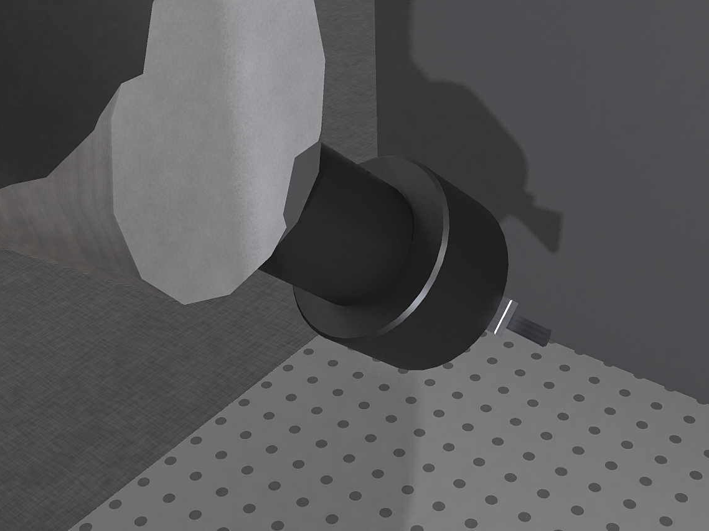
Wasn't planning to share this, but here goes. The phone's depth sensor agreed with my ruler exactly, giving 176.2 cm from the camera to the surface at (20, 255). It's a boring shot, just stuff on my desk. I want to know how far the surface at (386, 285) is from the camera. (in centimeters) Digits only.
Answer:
32.9
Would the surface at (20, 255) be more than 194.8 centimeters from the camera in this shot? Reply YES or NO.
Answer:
NO
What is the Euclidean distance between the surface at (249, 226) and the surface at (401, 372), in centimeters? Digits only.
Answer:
29.8
